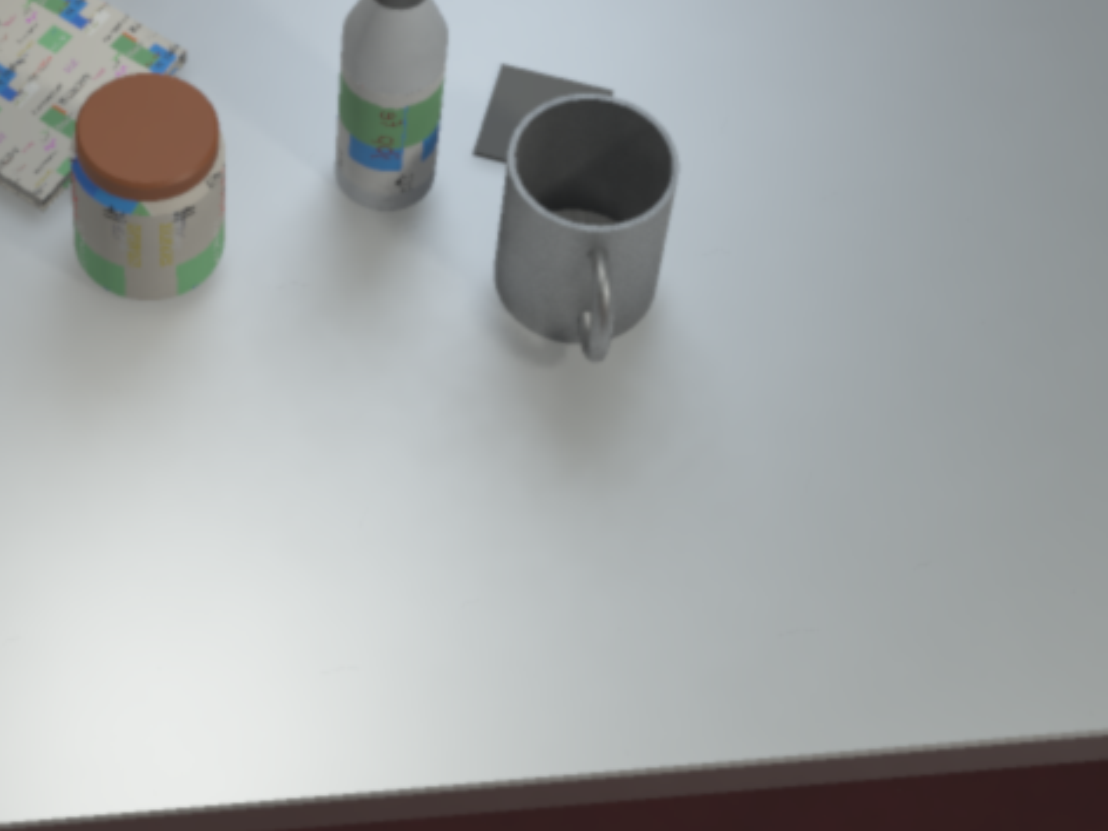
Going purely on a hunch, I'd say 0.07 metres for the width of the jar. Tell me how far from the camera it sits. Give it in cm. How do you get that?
Real size ≈ 7.3 cm
Opposite edges: (71, 186), (224, 186)
Size in the image = 224 - 71 = 153 px
Focal length ≈ 3300 px
Depth = focal length × real size / size in the image = 3300 × 7.3 / 153 = 157.5 cm
